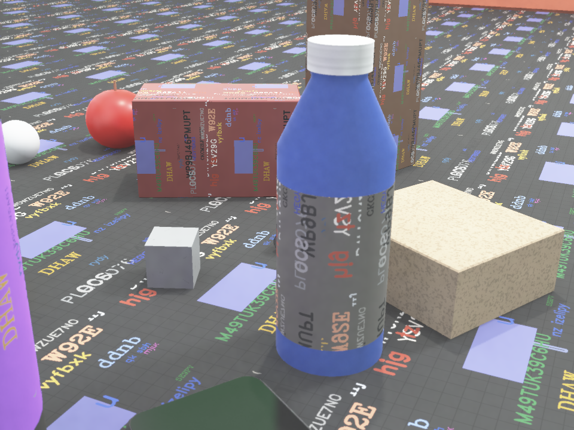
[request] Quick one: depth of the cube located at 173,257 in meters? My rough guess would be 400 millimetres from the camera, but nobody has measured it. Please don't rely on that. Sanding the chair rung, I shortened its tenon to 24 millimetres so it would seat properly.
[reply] 0.429 meters
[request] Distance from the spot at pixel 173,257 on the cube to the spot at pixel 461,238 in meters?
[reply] 0.171 meters
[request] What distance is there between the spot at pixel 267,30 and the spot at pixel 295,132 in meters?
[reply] 1.169 meters
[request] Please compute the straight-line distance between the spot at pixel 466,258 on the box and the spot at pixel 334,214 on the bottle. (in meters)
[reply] 0.101 meters
